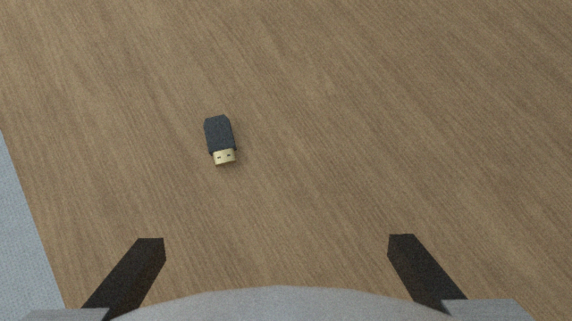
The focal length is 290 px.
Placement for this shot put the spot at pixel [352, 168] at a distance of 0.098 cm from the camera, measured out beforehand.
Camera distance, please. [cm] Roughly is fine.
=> About 25 cm, going by the photo. Is 0.098 cm a typo?
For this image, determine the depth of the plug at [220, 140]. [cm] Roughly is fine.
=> 24 cm
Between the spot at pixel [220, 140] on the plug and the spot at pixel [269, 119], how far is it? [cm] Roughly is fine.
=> 5 cm
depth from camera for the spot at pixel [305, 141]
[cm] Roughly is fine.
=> 25 cm
